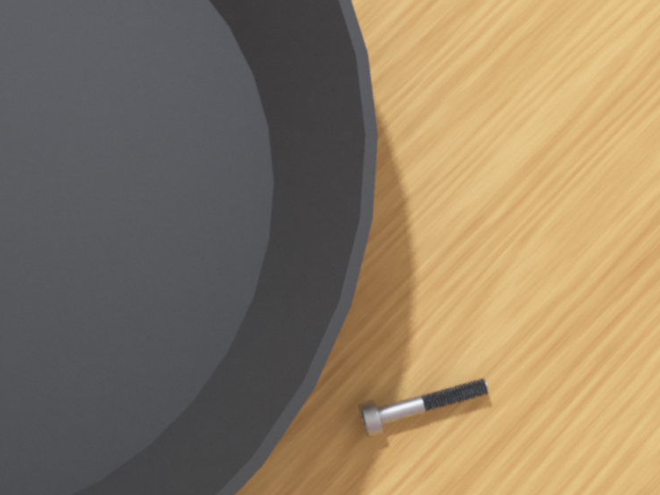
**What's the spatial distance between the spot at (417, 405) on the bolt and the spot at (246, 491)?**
5.1 centimeters or so.

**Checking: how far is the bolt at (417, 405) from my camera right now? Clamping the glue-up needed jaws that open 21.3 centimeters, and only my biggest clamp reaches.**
26.9 centimeters, roughly.

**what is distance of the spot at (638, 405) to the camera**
The spot at (638, 405) sits about 27.7 centimeters away.

